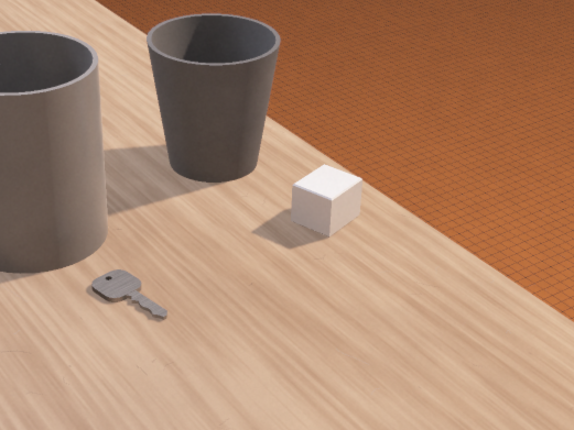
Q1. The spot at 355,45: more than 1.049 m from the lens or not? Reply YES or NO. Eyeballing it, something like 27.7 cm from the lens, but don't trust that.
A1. YES

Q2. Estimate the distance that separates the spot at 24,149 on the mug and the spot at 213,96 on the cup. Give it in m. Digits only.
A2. 0.142

